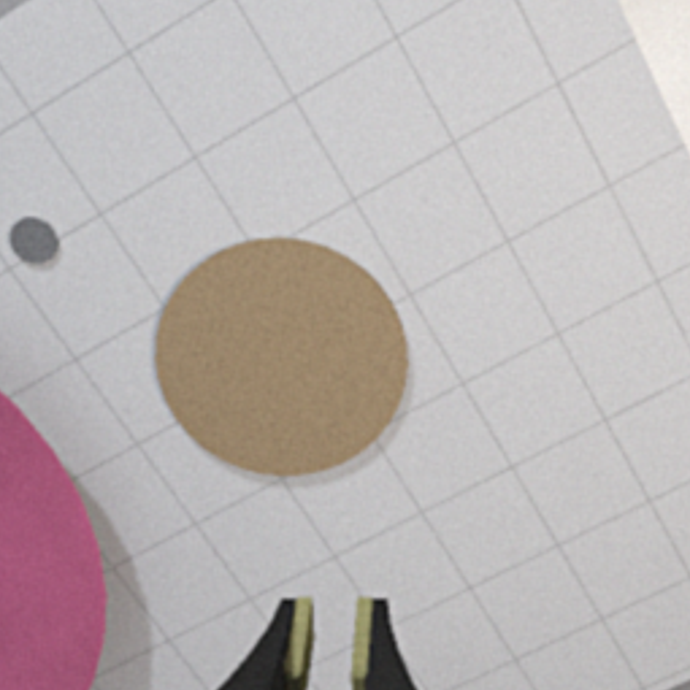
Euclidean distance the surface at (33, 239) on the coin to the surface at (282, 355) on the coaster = 4 in
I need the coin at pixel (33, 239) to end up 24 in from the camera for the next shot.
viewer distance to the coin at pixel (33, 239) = 13 in
